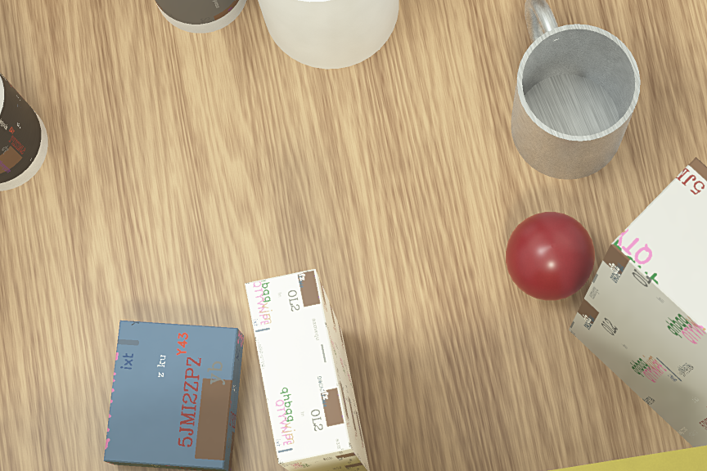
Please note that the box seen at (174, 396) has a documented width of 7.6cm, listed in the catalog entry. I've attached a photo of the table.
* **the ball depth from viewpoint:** 81.8cm
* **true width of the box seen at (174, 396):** 7.6cm
